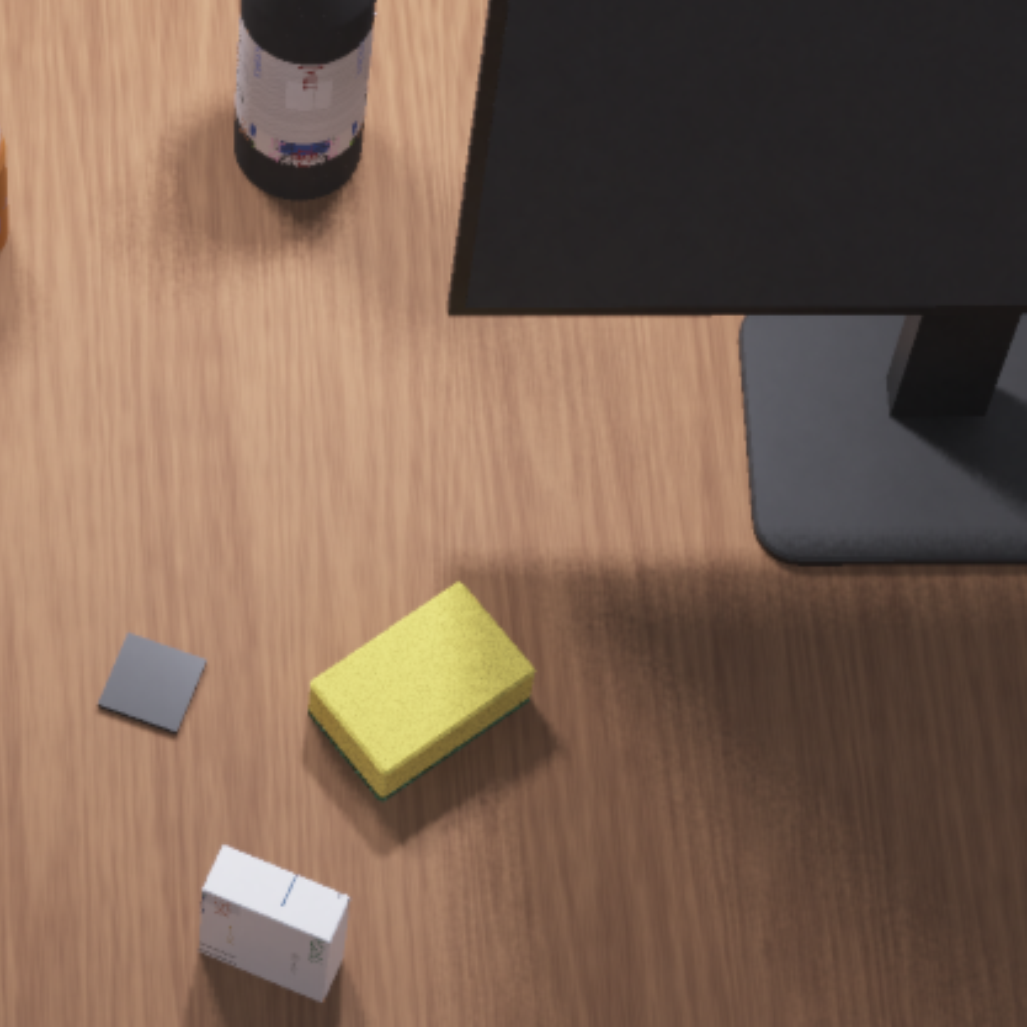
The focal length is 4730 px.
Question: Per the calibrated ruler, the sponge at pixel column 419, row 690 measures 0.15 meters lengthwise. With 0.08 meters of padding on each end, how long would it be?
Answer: That comes to 0.31 meters.

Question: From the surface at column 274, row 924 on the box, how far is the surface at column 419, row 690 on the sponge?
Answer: It comes to 0.24 meters.

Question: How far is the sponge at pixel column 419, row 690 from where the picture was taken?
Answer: The camera is 3.47 meters from the sponge at pixel column 419, row 690.

